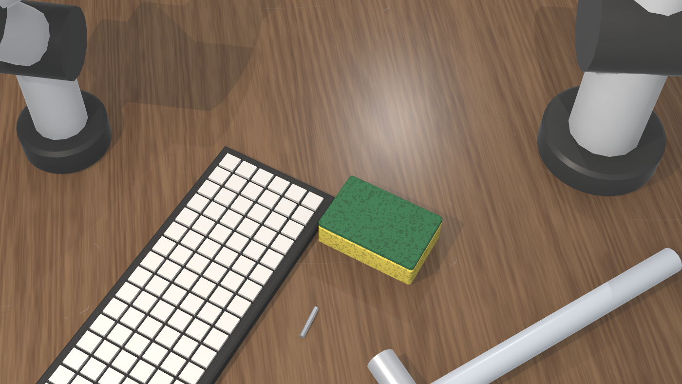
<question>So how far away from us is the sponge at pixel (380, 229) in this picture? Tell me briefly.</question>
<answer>Approximately 35.6 inches.</answer>
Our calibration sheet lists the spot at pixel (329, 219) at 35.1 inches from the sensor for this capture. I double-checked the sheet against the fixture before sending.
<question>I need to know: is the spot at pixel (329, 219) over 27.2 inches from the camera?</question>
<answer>Yes</answer>
